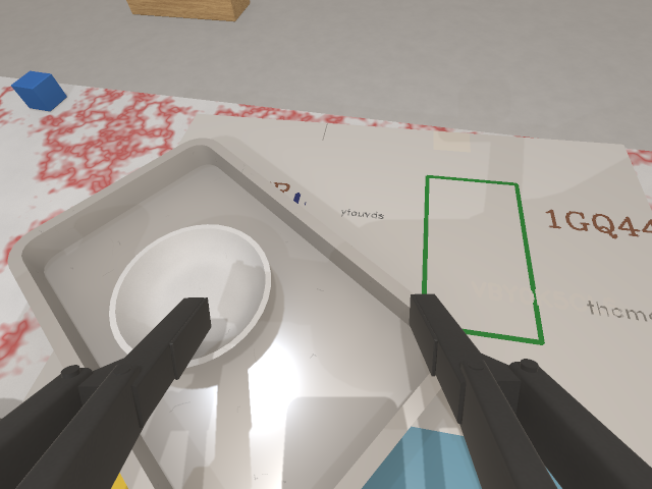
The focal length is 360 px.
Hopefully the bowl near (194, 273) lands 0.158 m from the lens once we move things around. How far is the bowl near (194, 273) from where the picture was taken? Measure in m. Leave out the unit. 0.207
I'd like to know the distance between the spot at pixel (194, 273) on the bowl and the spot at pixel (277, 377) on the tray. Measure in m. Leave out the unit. 0.077
